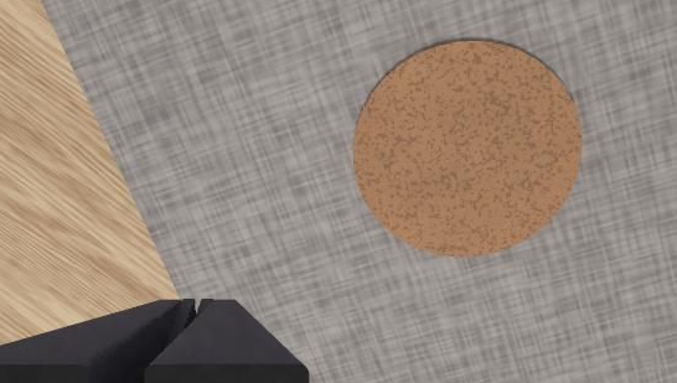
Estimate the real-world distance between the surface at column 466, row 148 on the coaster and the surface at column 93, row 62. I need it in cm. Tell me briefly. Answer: 17.6 cm
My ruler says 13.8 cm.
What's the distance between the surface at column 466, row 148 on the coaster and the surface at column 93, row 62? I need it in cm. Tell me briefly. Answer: 13.8 cm, going by the figure you gave.
